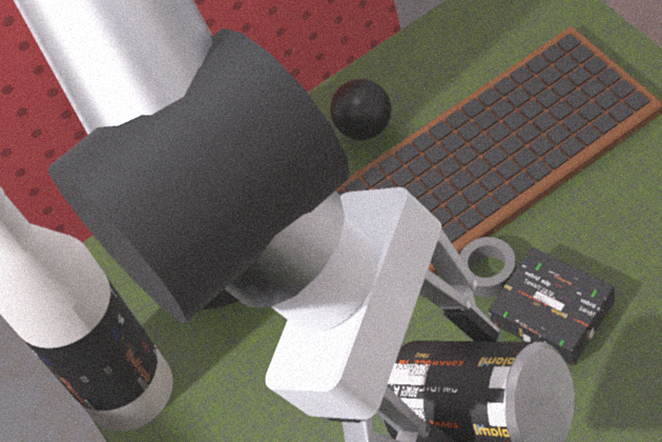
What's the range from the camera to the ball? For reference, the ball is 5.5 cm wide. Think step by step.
Real size ≈ 5.5 cm (your figure)
Opposite edges: (330, 109), (391, 109)
Size in the image = 391 − 330 = 61 px
Focal length ≈ 1250 px
Depth = focal length × real size / size in the image = 1250 × 5.5 / 61 = 112.7 cm
